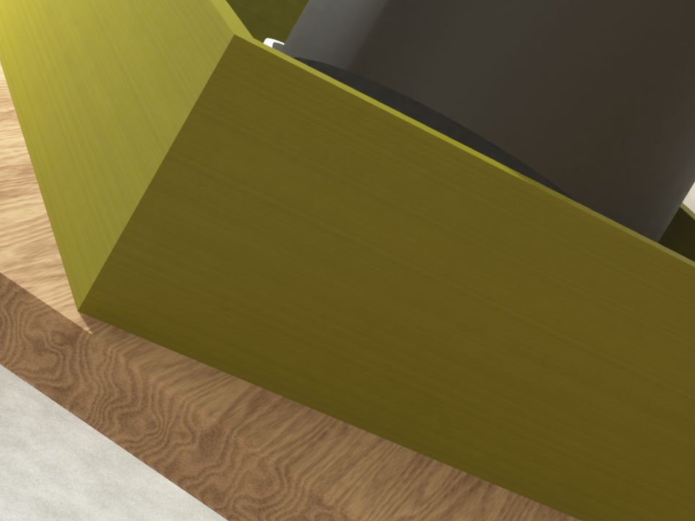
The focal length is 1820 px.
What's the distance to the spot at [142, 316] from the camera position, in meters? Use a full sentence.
Relative to the camera, the spot at [142, 316] sits at a depth of 0.687 m.
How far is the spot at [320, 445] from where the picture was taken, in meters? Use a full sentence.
Measured from the camera, the spot at [320, 445] is 0.691 m away.
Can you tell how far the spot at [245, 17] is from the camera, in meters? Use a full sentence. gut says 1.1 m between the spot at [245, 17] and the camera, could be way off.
Relative to the camera, the spot at [245, 17] sits at a depth of 1.061 m.
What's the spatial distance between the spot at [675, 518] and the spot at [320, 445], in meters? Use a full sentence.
The vector from the spot at [675, 518] to the spot at [320, 445] has a length of 0.19 m.
